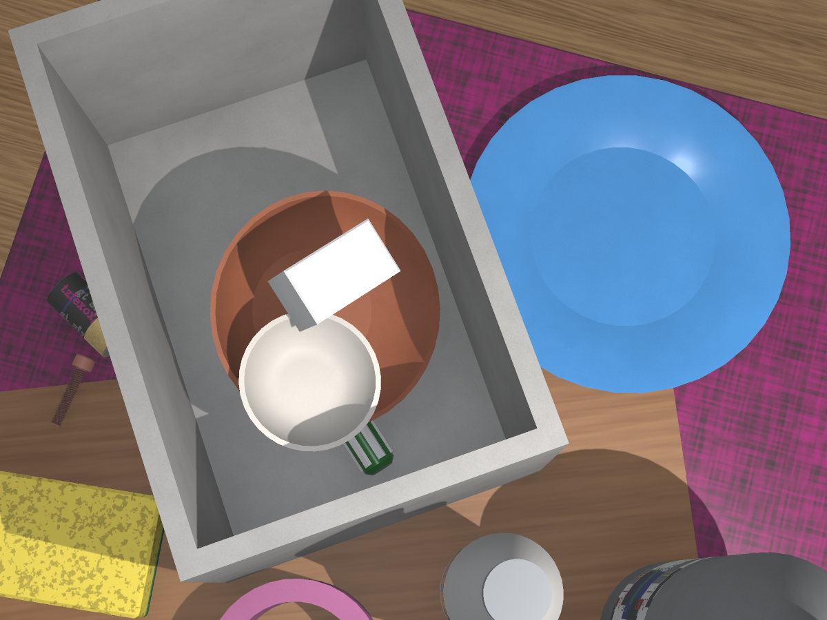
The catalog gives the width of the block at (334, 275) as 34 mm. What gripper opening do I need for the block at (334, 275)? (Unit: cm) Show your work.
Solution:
Physical span: about 3.4 cm (your figure)
No estimate is needed, so the answer is 3.4 cm.
